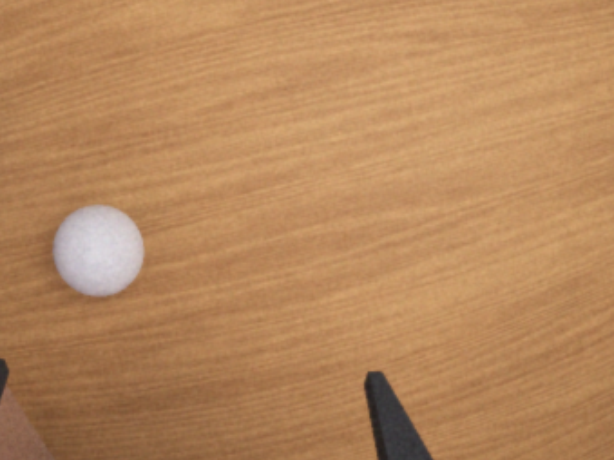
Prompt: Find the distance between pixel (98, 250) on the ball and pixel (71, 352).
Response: Around 7.7 centimetres.

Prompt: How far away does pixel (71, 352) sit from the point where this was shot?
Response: Around 23.8 centimetres.

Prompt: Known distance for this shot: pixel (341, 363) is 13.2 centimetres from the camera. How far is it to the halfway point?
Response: 6.6 centimetres.

